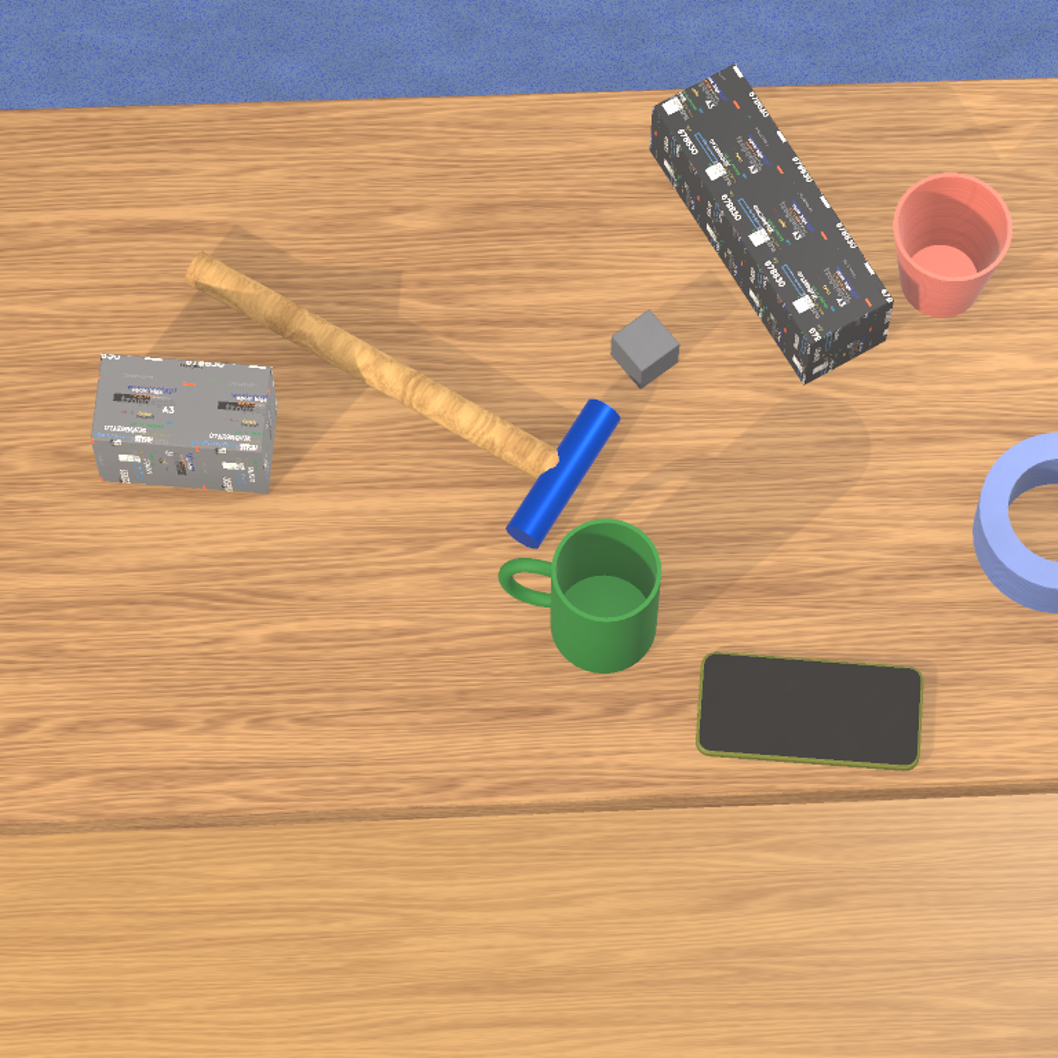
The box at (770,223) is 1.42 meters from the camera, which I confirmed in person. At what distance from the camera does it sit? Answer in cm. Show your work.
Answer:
Distance from the camera ≈ 142.0 cm (your figure)
So the depth is 142.0 cm.
